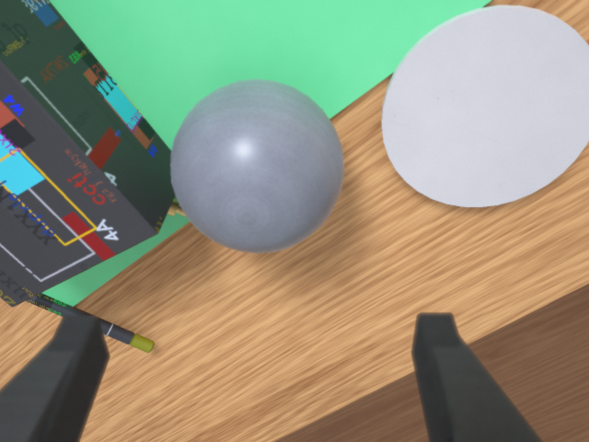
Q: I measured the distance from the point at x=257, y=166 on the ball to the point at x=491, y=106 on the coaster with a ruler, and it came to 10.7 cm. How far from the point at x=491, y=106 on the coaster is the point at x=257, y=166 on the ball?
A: 10.7 cm
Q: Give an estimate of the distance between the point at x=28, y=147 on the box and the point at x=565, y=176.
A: about 22.3 cm
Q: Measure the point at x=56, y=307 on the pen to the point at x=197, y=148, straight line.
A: about 17.1 cm
